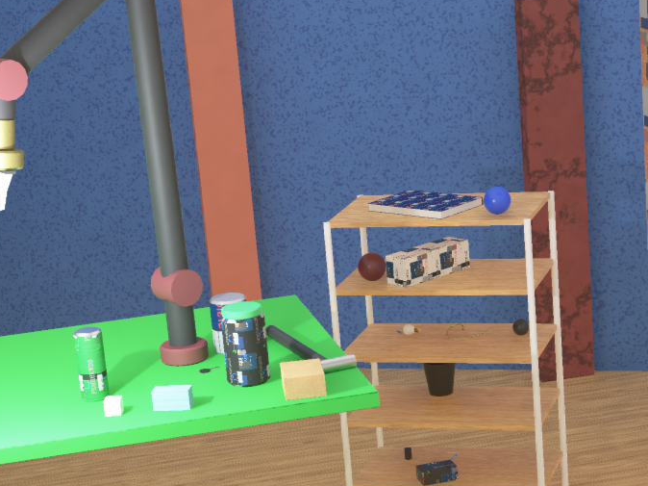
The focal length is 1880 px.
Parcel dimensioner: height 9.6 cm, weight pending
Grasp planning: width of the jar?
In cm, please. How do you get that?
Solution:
Depth ≈ 351.2 cm
Endpoints: (224, 346), (266, 342)
Size in pixels = √((266 - 224)² + (346 - 342)²) = 42 px
Actual size = depth · size in pixels / focal length = 351.2 · 42 / 1880 = 7.8 cm
